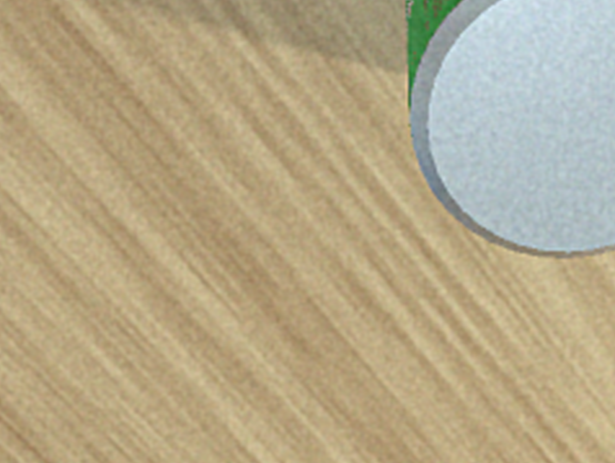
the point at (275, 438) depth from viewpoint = 17.6 inches
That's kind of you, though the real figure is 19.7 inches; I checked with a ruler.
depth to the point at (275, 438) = 19.7 inches
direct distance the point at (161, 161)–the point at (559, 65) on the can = 7.6 inches
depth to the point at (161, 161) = 17.5 inches
